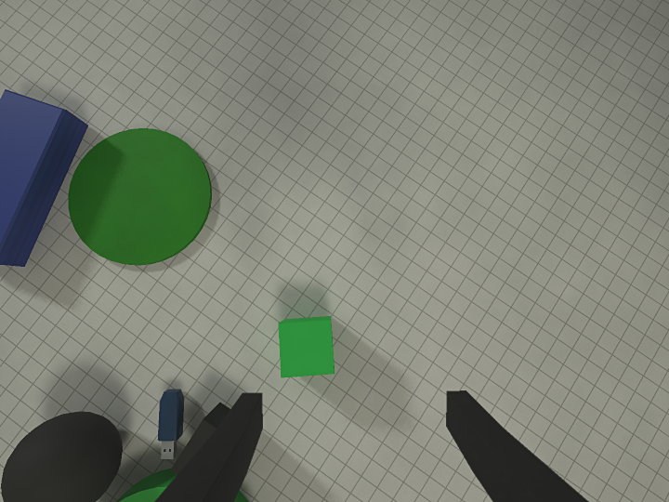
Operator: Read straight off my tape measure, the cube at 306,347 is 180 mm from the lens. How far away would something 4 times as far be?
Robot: 720 mm
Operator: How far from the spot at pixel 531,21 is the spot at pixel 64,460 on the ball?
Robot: 368 mm
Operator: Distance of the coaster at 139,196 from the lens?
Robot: 212 mm
